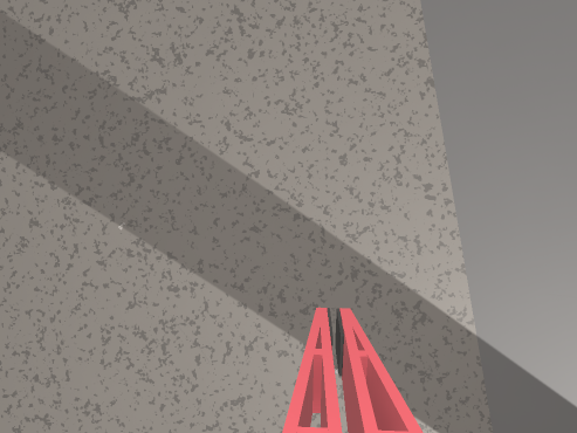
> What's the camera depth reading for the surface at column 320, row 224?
That's 8.9 inches.
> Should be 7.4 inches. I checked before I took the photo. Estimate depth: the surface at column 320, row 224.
According to the information above, 7.4 inches.
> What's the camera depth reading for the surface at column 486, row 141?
The camera is 7.2 inches from the surface at column 486, row 141.
